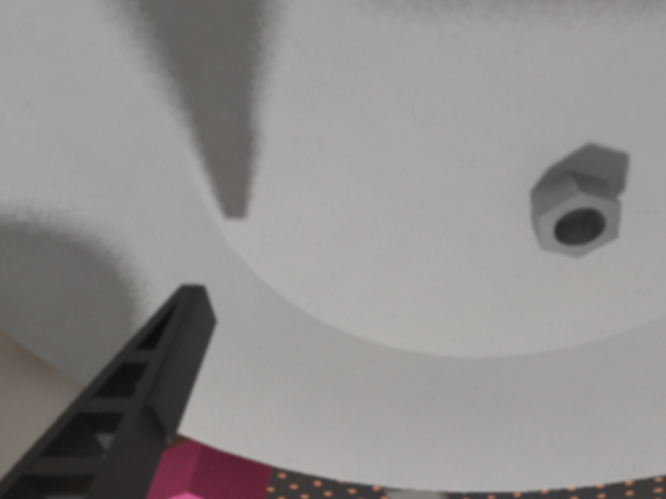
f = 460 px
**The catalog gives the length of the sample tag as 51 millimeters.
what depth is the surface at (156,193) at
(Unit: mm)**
It's about 104 millimeters away.

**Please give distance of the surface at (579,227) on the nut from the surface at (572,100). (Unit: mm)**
They're about 30 millimeters apart.

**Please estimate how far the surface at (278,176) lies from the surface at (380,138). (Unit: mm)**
About 24 millimeters, straight-line.

